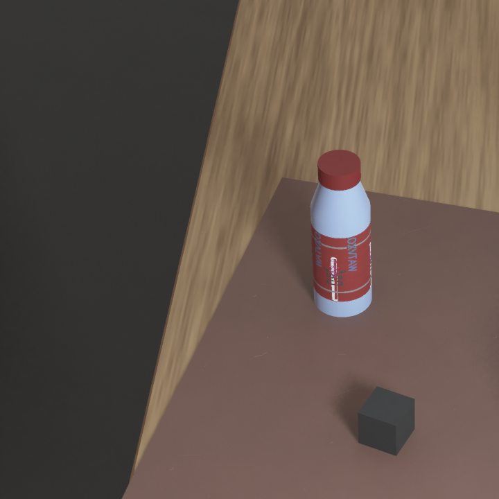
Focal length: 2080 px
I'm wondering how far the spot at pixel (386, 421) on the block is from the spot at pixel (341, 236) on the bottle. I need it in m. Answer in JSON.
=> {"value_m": 0.15}
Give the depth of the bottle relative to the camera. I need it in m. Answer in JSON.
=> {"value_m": 1.46}
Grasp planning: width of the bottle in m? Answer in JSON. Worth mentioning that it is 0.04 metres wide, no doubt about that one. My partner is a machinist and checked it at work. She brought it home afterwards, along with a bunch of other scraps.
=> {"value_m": 0.04}
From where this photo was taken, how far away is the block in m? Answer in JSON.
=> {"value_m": 1.34}
